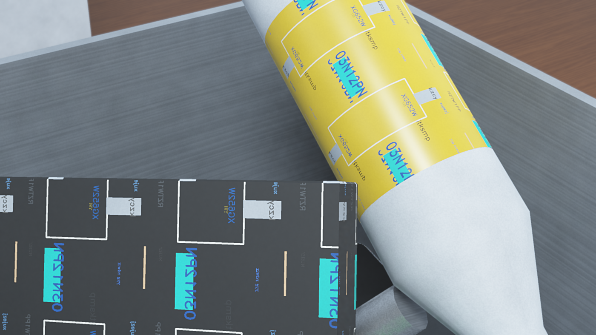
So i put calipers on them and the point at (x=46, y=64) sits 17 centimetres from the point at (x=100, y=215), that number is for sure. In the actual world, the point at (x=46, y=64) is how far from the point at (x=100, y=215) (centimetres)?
17
